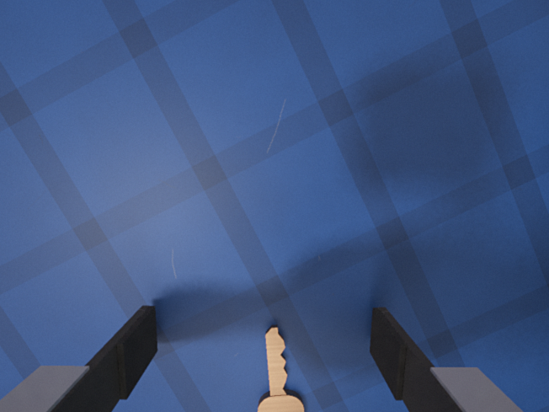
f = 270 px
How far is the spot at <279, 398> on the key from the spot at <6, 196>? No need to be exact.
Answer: About 15 centimetres
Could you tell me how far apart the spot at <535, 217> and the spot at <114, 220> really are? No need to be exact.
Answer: About 18 centimetres
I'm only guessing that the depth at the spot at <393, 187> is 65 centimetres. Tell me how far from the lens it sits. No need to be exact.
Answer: About 11 centimetres
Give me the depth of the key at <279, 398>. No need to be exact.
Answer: About 12 centimetres
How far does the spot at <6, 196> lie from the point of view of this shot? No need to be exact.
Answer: About 11 centimetres
